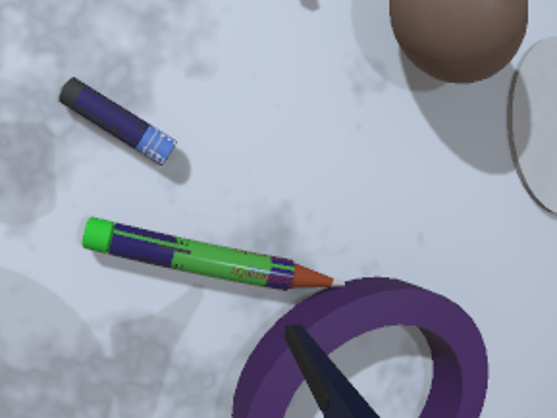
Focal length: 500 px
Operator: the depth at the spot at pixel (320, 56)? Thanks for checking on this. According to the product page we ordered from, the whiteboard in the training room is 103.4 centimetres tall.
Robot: approx. 19 centimetres
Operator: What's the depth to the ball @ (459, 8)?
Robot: approx. 15 centimetres
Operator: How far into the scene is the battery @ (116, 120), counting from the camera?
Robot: approx. 16.1 centimetres
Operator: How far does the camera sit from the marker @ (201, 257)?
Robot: approx. 17.1 centimetres
